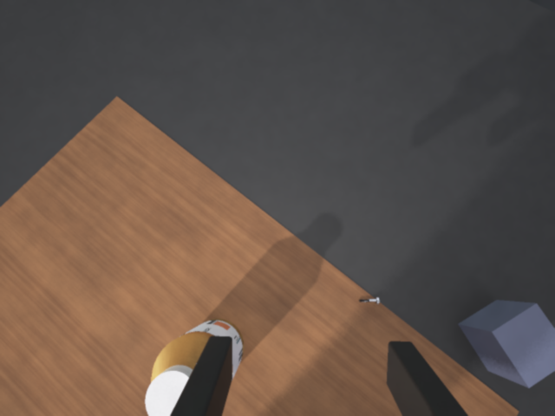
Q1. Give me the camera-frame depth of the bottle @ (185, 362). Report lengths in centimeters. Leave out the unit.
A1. 20.1

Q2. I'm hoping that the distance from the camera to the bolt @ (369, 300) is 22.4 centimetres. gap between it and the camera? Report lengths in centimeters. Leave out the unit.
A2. 32.4

